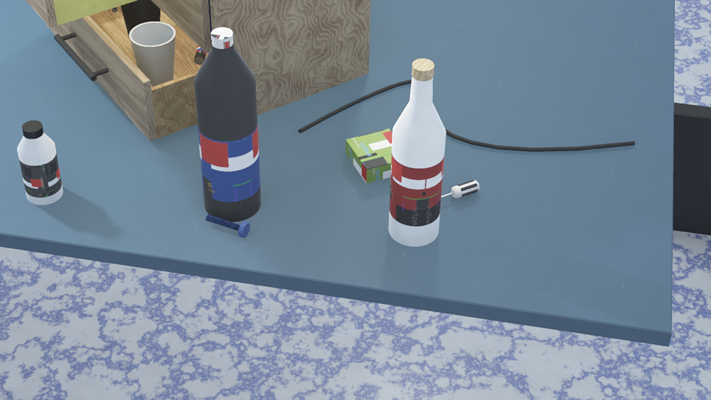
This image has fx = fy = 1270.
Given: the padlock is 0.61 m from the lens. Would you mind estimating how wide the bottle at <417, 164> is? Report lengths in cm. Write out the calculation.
Distance ≈ 180.3 cm
Endpoints: (391, 150), (443, 154)
Apparent span = √((443 − 391)² + (154 − 150)²) = 52 px
Real span = distance × apparent span ÷ focal length = 180.3 × 52 ÷ 1270 = 7.4 cm
